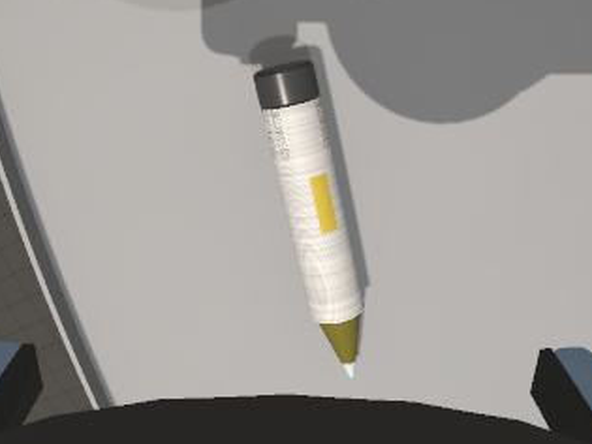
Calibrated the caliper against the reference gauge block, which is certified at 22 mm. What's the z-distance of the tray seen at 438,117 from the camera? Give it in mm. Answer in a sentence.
Measured from the camera, the tray seen at 438,117 is 196 mm away.
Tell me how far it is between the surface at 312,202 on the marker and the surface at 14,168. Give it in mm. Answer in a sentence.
The 3D distance between the surface at 312,202 on the marker and the surface at 14,168 comes to 104 mm.
